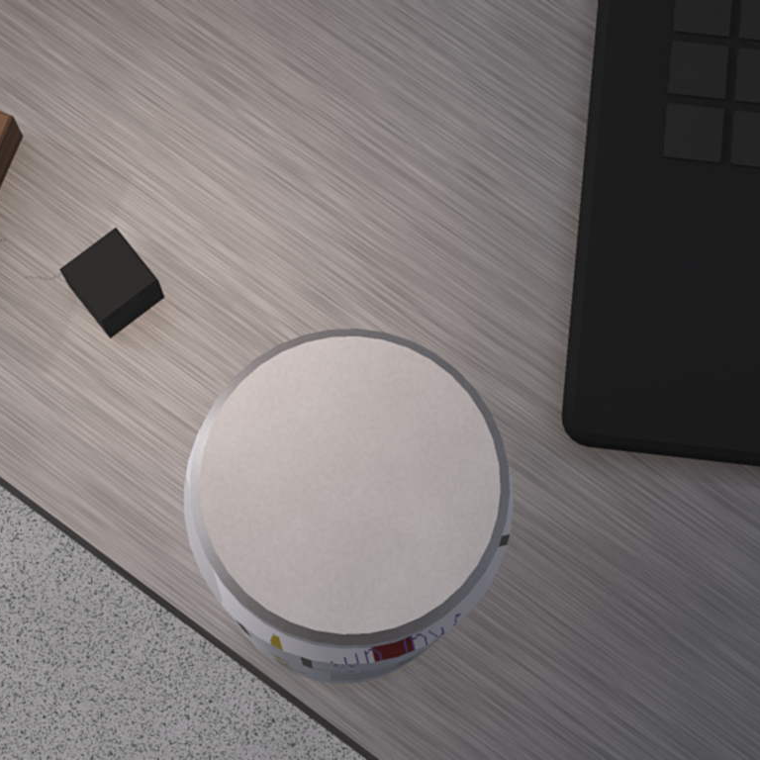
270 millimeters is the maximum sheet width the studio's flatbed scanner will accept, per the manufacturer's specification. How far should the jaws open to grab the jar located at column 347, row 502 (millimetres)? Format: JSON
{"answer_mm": 65}

